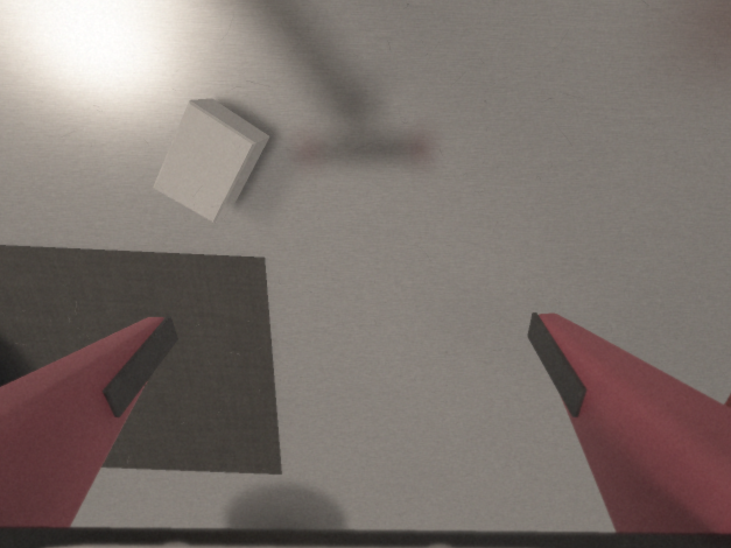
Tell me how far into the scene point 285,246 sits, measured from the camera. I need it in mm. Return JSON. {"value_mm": 271}
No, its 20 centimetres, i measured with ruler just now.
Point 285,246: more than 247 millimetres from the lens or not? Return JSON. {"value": false}
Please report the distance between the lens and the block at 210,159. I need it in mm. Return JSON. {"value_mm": 156}
